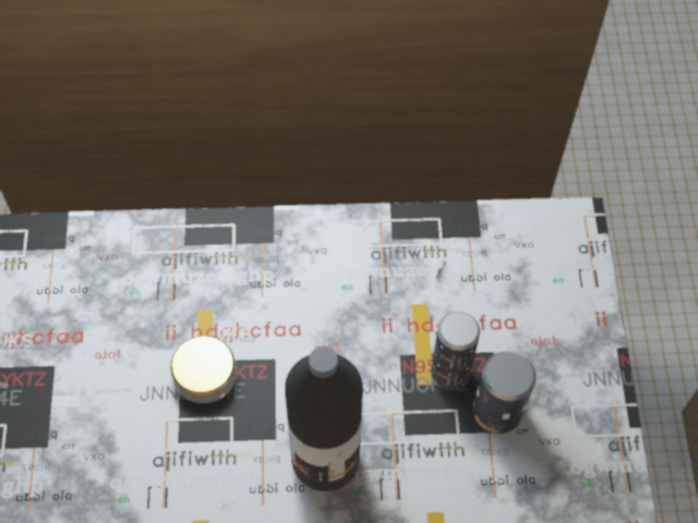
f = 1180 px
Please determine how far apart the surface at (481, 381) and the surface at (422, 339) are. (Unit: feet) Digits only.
0.5

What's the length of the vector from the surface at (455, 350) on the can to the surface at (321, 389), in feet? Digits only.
0.8

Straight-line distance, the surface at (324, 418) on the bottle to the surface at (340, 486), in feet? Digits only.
0.8

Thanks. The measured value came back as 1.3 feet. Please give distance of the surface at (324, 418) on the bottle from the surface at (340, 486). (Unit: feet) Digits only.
1.3

